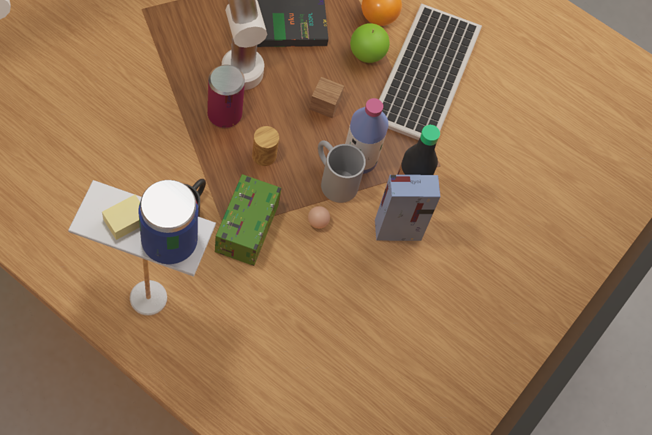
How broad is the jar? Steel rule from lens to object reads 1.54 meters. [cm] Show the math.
Depth = 154.0 cm (your figure)
Opposite edges: (139, 222), (198, 222)
Span in pixels = 198 - 139 = 59 px
Focal length ~ 1100 px
True span = depth * span in pixels / focal length = 154.0 * 59 / 1100 = 8.3 cm
